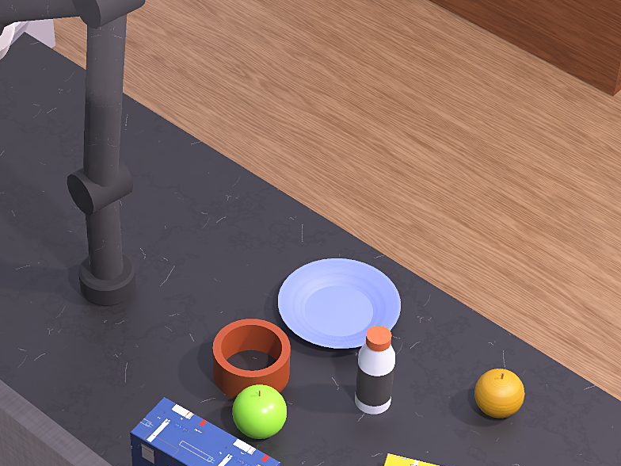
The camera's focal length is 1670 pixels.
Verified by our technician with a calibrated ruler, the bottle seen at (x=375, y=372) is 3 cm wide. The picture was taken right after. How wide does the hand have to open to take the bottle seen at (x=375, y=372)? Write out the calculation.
Actual size ≈ 3.0 cm, as given
No estimate is needed, so the answer is 3.0 cm.
